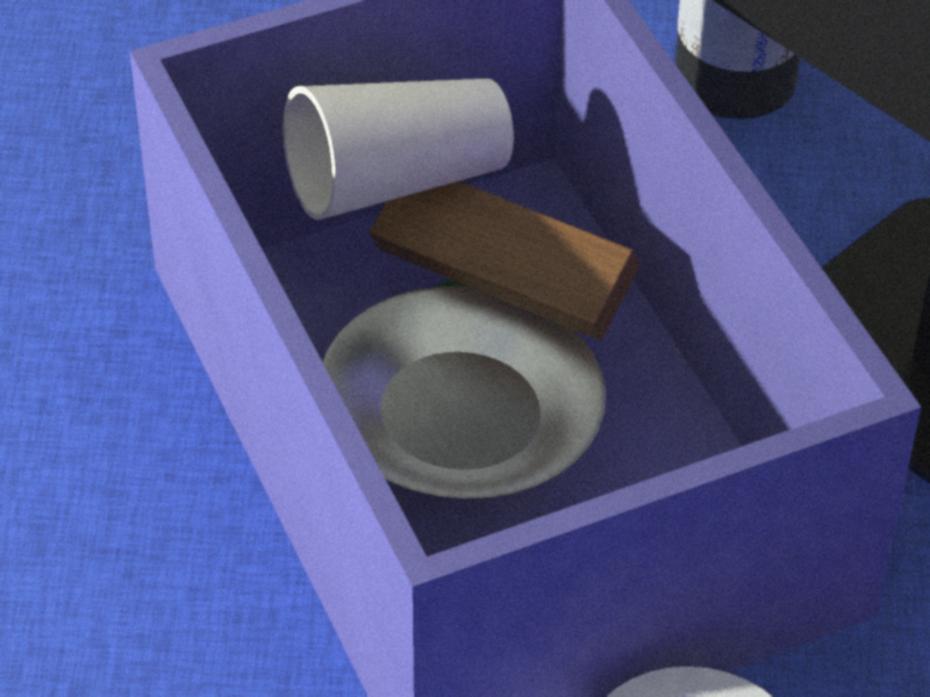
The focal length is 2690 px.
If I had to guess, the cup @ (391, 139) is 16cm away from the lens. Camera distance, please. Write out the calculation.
True size ≈ 6.1 cm
Opposite edges: (395, 82), (400, 196)
Size in pixels = √((400 − 395)² + (196 − 82)²) = 114 px
Distance = focal length × true size ÷ size in pixels = 2690 × 6.1 ÷ 114 = 143.9 cm
